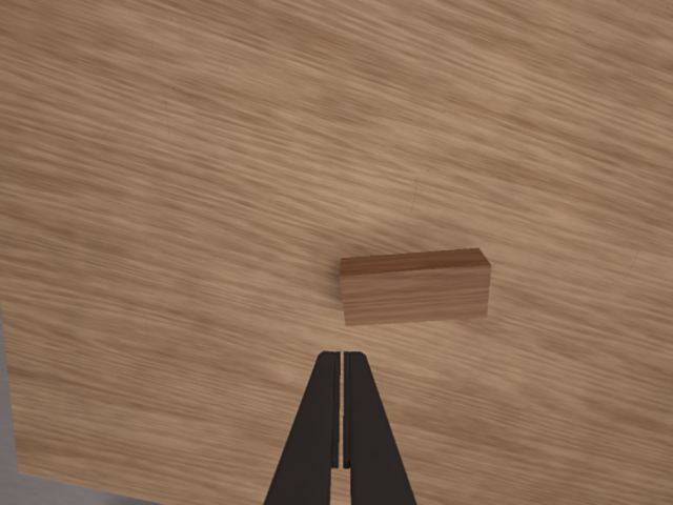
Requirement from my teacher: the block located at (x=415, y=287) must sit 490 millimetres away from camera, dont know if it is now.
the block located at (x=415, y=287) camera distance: 266 millimetres
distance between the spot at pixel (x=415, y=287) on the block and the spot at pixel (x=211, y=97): 187 millimetres
